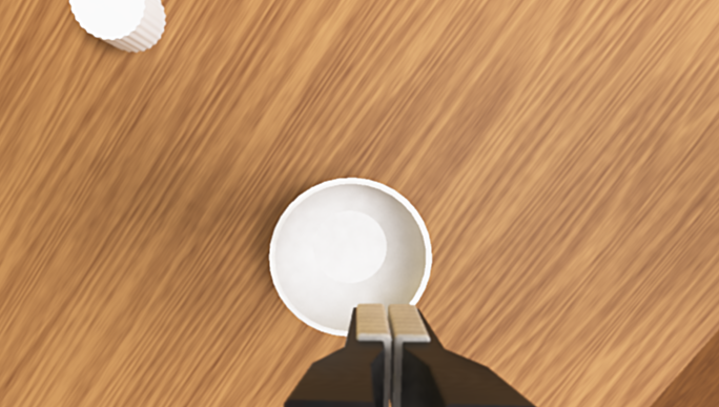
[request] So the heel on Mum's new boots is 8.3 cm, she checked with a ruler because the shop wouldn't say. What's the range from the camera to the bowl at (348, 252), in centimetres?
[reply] About 25 cm
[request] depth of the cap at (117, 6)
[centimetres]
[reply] About 21 cm
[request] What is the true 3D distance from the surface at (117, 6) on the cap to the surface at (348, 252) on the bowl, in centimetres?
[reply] About 20 cm
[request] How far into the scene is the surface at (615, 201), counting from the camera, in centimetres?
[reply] About 26 cm
